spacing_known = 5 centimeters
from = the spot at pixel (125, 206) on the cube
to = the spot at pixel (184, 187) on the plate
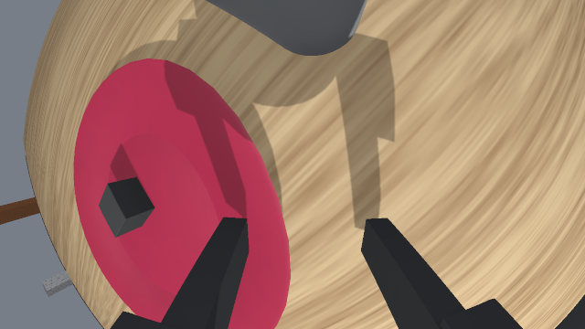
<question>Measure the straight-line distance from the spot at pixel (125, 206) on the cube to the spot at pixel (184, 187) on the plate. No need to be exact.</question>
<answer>5 centimeters</answer>
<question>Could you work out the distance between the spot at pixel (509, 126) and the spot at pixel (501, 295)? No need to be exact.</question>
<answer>13 centimeters</answer>
